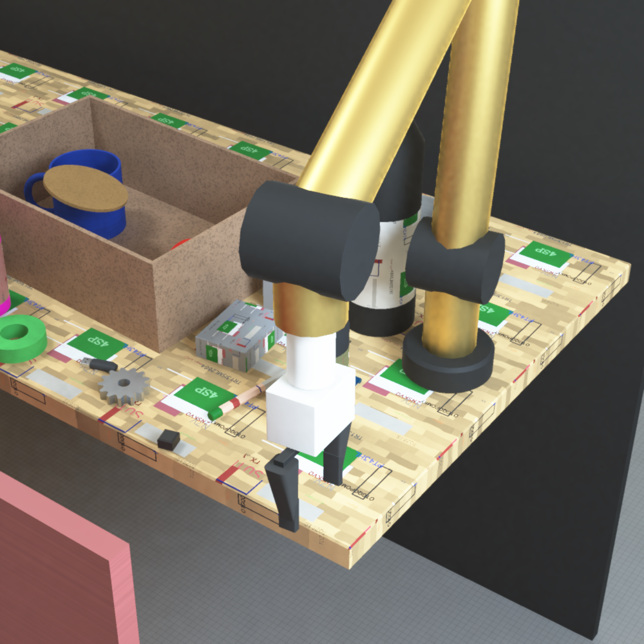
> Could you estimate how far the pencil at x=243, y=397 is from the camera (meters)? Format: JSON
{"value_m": 1.386}
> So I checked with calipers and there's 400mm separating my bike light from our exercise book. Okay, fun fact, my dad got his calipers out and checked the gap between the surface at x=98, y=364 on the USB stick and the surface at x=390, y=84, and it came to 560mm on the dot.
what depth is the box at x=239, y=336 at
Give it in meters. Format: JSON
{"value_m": 1.442}
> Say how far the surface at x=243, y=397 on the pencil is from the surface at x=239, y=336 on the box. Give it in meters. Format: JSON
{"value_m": 0.09}
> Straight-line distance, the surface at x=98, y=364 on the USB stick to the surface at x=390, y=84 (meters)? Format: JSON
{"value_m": 0.56}
